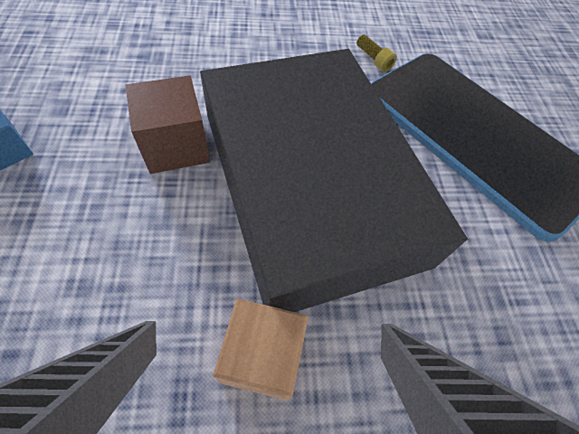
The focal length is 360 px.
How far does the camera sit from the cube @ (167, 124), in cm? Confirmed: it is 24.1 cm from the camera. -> 24.1
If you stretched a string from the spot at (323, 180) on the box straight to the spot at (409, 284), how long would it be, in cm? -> 9.5
